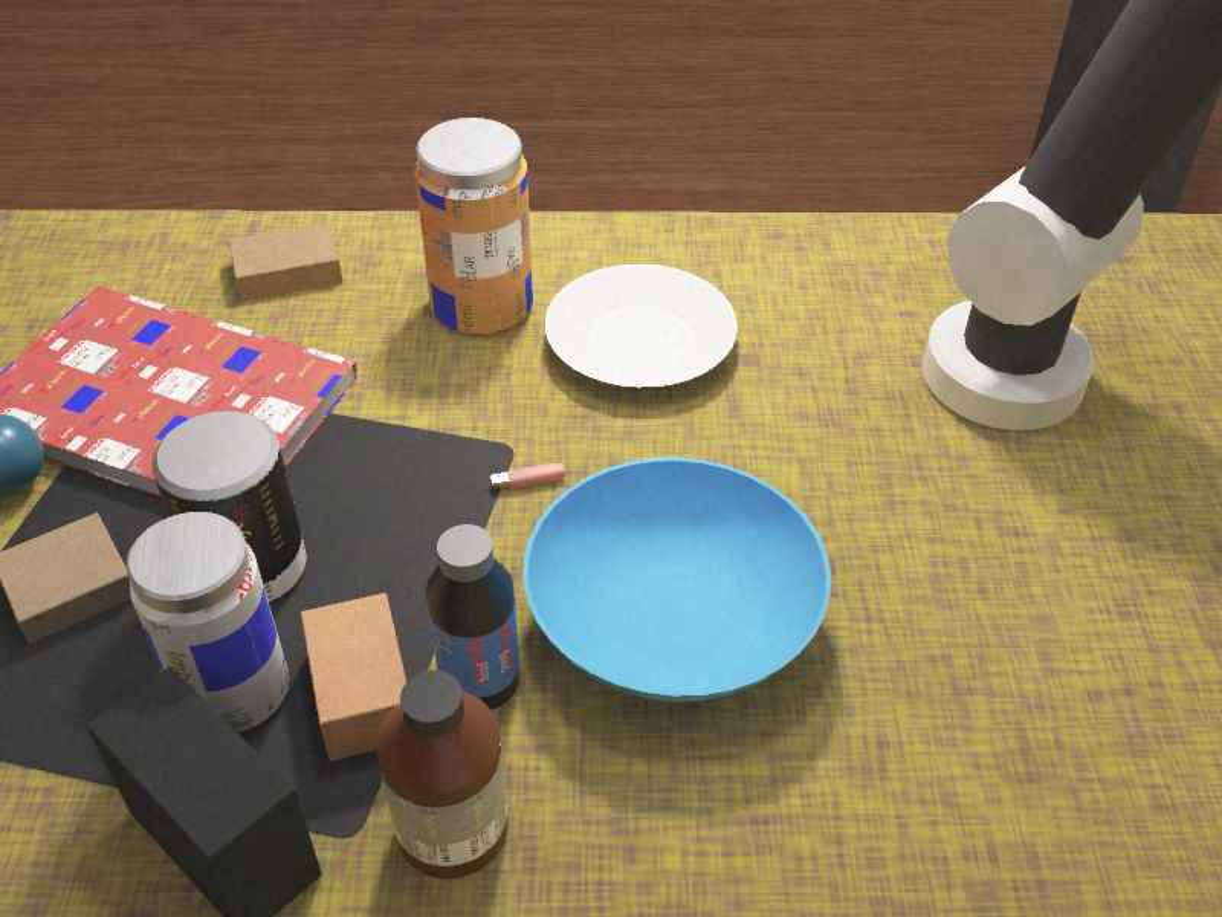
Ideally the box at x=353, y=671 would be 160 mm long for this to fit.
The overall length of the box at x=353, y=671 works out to 89 mm.
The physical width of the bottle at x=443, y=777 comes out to 59 mm.
